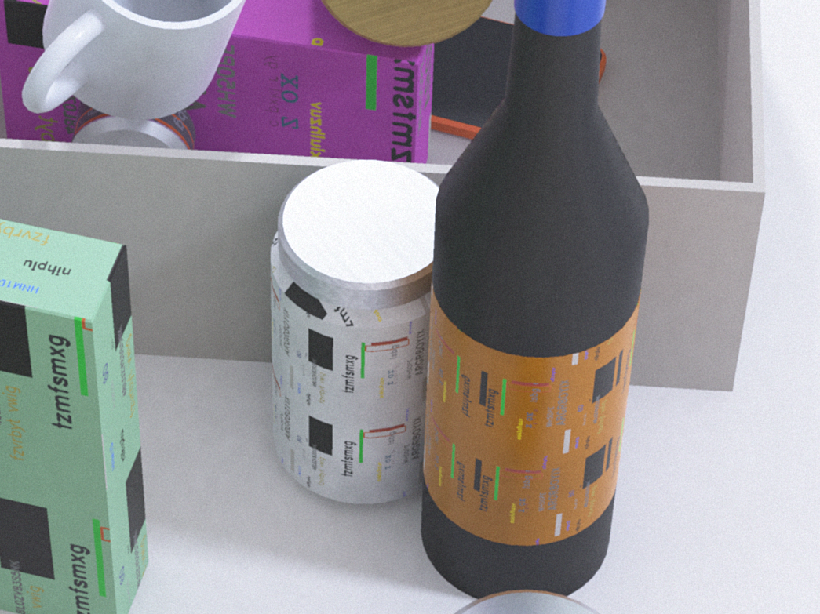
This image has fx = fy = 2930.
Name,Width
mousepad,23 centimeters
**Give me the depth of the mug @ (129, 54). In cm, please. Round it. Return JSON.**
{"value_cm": 117}

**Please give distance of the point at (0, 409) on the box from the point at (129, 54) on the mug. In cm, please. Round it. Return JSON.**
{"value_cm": 18}

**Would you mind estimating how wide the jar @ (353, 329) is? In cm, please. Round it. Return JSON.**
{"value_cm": 6}

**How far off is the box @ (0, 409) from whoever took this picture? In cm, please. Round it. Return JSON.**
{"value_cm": 106}

